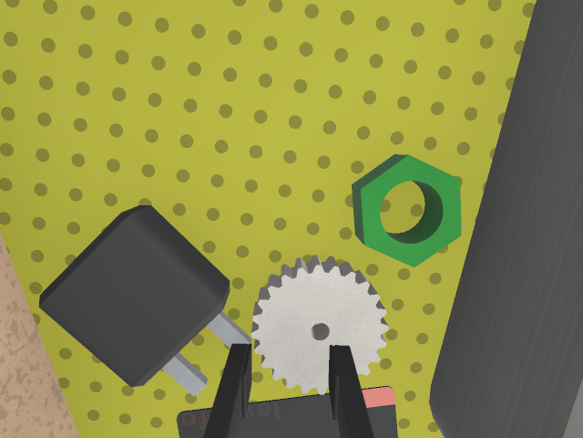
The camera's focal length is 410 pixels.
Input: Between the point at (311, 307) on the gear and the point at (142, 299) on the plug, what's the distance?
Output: 5.5 centimetres.
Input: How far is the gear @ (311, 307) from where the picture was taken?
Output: 14 centimetres.
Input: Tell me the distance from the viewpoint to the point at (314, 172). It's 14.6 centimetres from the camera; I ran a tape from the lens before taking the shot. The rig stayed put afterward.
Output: 14.6 centimetres.
